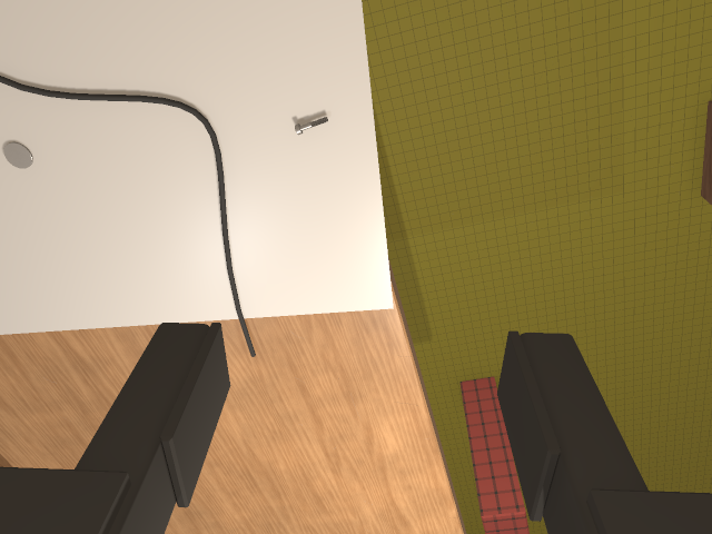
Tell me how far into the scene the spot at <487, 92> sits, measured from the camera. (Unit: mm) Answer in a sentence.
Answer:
Measured from the camera, the spot at <487, 92> is 1266 mm away.
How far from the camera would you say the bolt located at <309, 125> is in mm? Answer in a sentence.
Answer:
The bolt located at <309, 125> is at a depth of 400 mm.
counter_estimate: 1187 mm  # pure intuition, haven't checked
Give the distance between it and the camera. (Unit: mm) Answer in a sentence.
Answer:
The depth at the bolt located at <309, 125> is 400 mm.
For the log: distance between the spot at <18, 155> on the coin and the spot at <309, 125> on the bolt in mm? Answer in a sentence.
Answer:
A straight line from the spot at <18, 155> on the coin to the spot at <309, 125> on the bolt would be 236 mm long.
